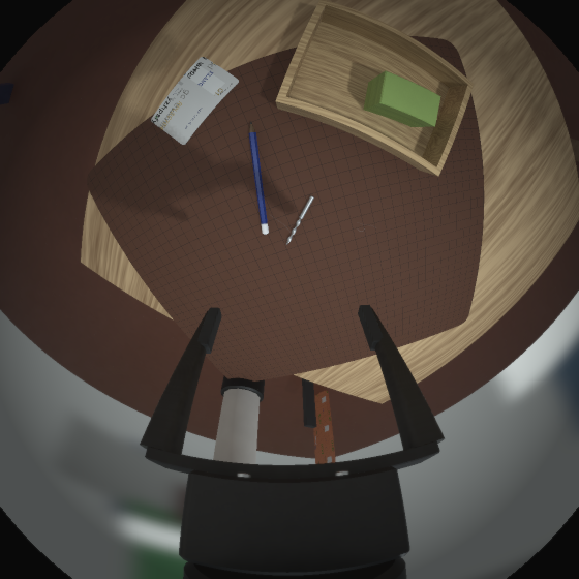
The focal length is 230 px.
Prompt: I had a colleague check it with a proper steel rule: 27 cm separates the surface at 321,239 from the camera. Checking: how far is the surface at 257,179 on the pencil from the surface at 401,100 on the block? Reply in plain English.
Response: The Euclidean distance from the surface at 257,179 on the pencil to the surface at 401,100 on the block measures 16.6 cm.

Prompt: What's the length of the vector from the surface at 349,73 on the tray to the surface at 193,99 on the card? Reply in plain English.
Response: Taking depth into account, the surface at 349,73 on the tray and the surface at 193,99 on the card are 16.7 cm apart.

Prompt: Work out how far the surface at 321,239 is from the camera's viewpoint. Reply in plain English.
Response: The camera sees the surface at 321,239 at a depth of 27 cm.

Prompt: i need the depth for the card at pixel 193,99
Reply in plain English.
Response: The z-distance from the camera to the card at pixel 193,99 is 16.5 cm.

